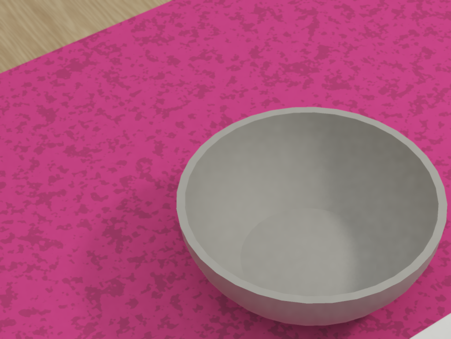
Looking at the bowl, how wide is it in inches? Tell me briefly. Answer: Around 3.7 inches, I'd say.
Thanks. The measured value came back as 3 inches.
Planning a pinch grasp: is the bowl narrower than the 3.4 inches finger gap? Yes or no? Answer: yes
